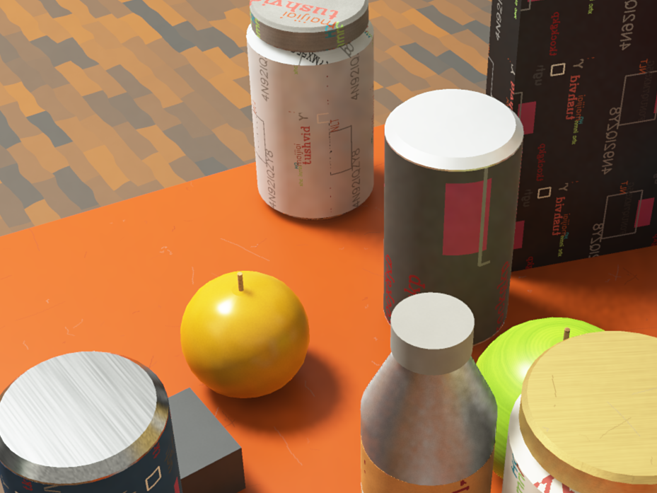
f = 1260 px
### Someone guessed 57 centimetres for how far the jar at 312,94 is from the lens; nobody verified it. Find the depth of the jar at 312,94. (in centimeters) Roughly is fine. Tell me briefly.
Estimated at 68 centimetres.

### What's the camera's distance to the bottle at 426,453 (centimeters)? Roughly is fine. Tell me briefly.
Looks like 46 centimetres.

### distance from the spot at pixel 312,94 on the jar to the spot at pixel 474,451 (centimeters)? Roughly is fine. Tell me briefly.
Straight line: 27 centimetres.

